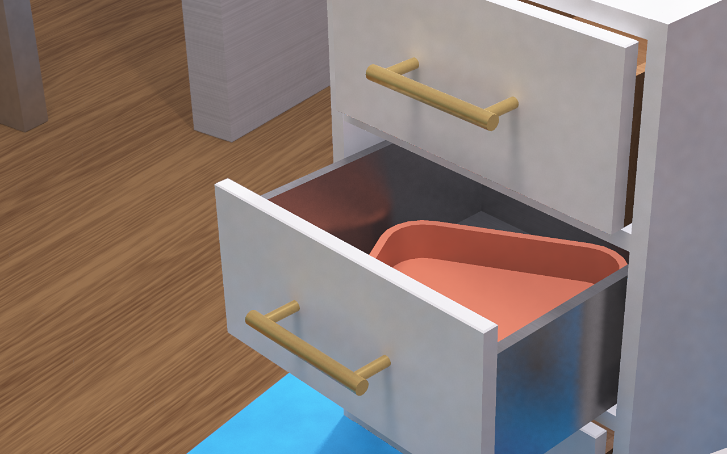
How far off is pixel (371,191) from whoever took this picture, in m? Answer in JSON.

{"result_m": 1.046}

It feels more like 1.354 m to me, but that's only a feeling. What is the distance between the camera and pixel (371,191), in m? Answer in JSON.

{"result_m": 1.046}

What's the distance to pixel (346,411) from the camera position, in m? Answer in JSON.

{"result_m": 1.166}

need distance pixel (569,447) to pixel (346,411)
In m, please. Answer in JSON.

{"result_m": 0.27}

